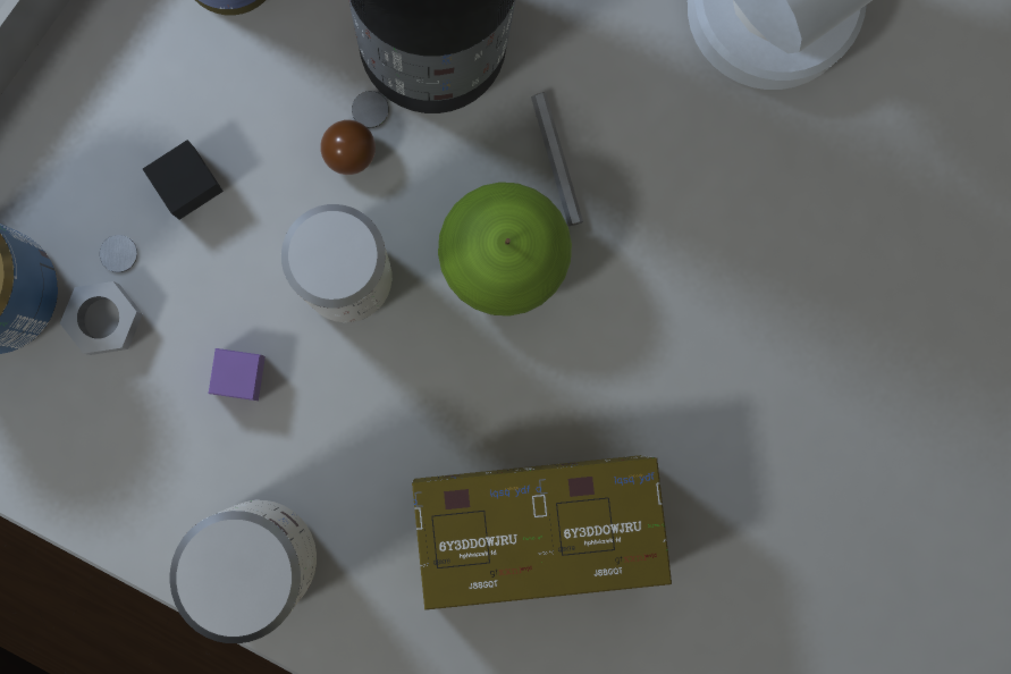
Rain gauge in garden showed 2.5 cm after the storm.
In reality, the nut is 4.2 cm wide.
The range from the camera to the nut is 94.8 cm.
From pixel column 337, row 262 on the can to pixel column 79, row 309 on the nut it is 19.4 cm.
